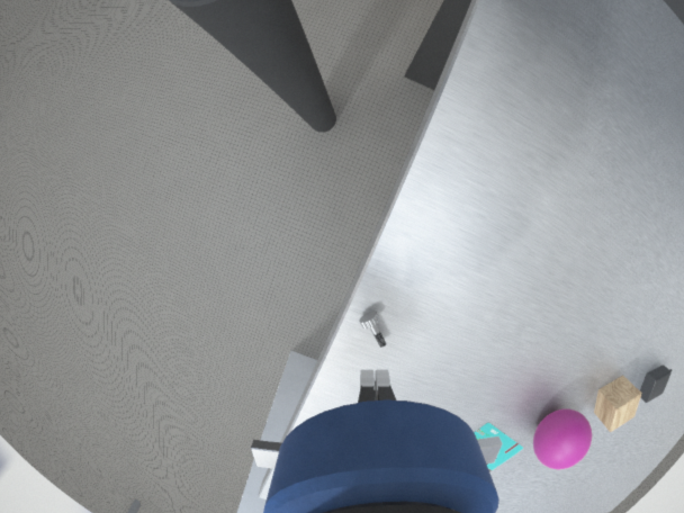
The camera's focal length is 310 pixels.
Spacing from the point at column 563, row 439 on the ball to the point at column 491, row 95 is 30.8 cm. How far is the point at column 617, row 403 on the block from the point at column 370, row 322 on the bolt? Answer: about 29.7 cm
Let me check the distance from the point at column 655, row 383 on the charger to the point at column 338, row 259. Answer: about 95.2 cm
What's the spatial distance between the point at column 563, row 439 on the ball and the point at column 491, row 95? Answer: 30.8 cm
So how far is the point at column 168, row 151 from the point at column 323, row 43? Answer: about 67.3 cm
